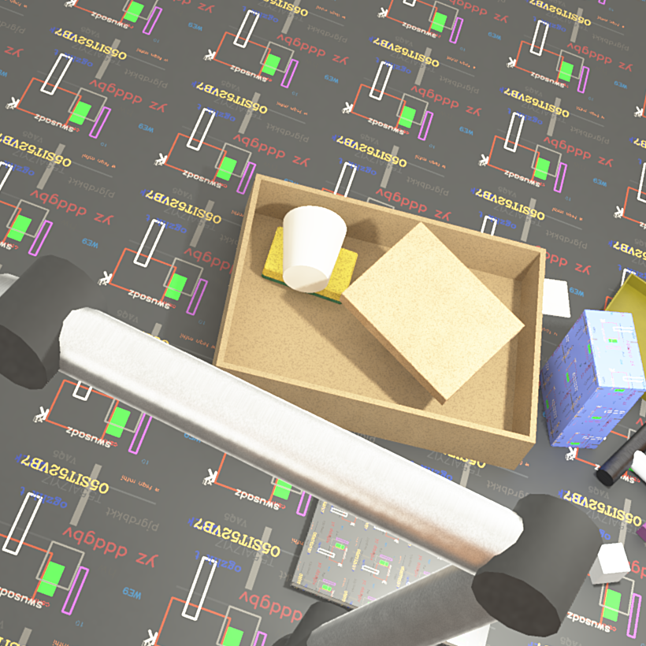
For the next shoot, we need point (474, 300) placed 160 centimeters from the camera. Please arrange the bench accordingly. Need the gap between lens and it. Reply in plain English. Roughly 176.3 centimeters from the viewpoint.
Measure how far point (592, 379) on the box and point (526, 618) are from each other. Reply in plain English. 61.8 centimeters
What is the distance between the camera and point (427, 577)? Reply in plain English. 127.5 centimeters from the camera.
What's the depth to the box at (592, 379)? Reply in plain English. 171.3 centimeters from the camera.
